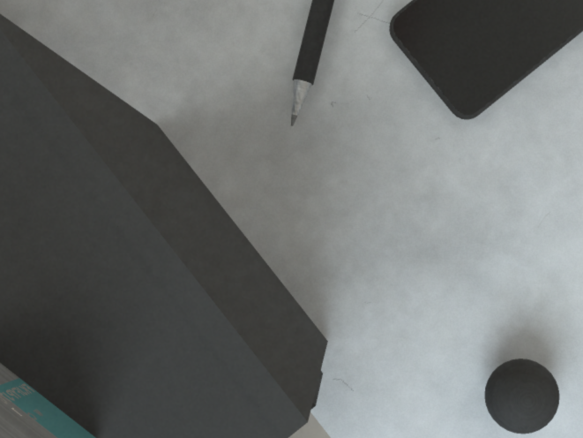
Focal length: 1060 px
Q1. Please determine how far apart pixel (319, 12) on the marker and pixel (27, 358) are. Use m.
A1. 0.336

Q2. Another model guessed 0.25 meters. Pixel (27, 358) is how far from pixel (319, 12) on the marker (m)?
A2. 0.336

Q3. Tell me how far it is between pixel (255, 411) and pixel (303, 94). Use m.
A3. 0.316

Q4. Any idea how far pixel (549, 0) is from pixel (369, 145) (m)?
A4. 0.129

